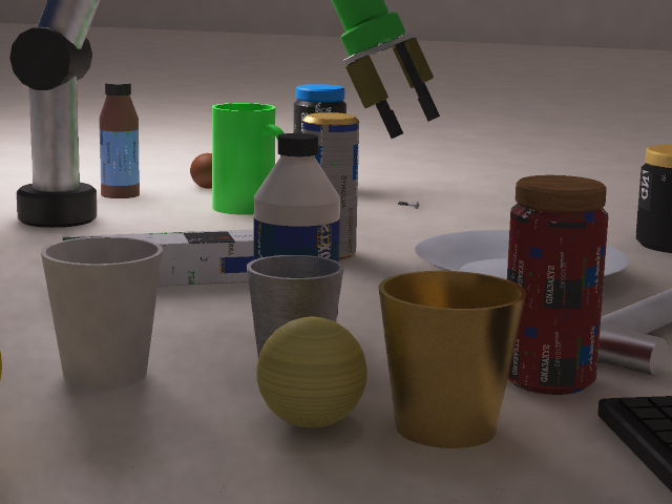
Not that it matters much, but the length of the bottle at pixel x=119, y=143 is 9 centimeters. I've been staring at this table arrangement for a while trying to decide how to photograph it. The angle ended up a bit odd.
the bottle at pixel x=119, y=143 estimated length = 9 centimeters
